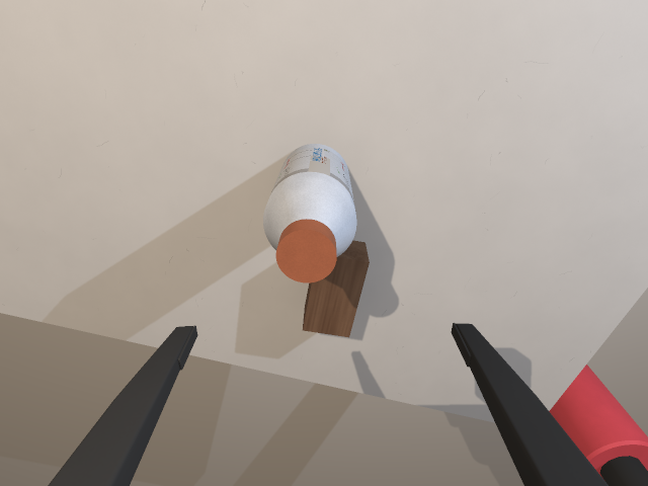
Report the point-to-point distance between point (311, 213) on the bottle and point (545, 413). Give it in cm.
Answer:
~13.1 cm.
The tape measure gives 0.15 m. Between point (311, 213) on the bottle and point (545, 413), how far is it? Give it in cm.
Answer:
15 cm.
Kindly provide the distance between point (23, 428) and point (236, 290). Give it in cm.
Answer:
~176.7 cm.
